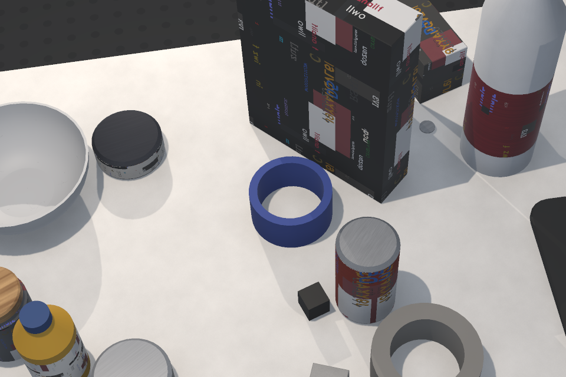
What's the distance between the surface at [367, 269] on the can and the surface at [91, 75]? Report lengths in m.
0.513 m
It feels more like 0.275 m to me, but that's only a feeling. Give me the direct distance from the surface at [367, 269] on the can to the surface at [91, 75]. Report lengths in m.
0.513 m
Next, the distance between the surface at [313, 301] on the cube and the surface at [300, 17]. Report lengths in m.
0.304 m
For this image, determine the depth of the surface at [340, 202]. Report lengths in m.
1.238 m
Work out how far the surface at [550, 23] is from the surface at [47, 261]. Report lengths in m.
0.615 m
